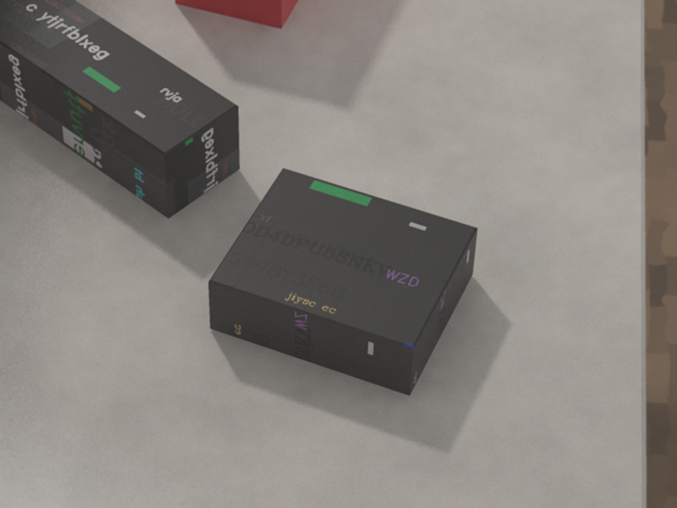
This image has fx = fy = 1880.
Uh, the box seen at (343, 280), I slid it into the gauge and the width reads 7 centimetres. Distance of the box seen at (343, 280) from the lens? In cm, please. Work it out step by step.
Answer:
Physical size ≈ 7.0 cm (your figure)
Endpoints: (235, 241), (452, 314)
Apparent size = √((452 − 235)² + (314 − 241)²) = 229 px
Distance from the camera = focal length × physical size / apparent size = 1880 × 7.0 / 229 = 57.5 cm
